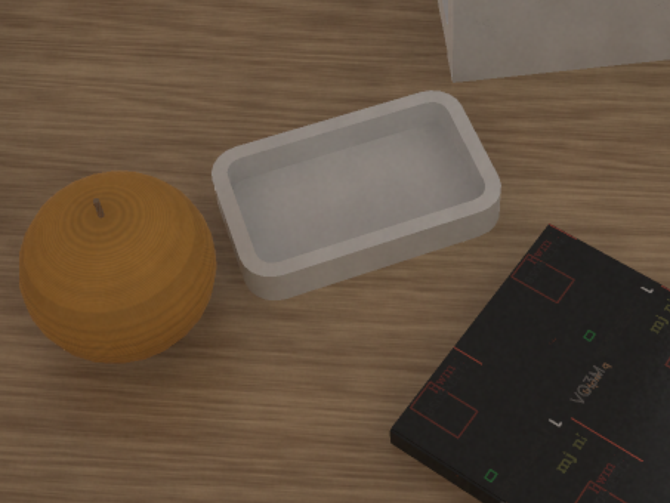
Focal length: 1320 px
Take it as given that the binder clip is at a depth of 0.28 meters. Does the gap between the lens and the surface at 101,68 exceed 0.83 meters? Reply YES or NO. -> NO.
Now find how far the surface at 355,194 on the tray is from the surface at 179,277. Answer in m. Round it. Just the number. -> 0.12
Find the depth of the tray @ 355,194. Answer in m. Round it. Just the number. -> 0.62
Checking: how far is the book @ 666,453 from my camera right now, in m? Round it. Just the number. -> 0.53
